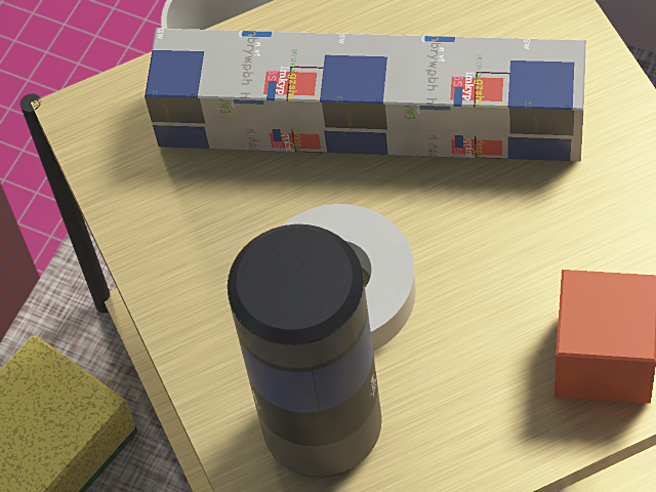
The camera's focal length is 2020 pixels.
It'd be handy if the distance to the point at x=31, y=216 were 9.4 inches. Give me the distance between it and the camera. Around 88 inches.
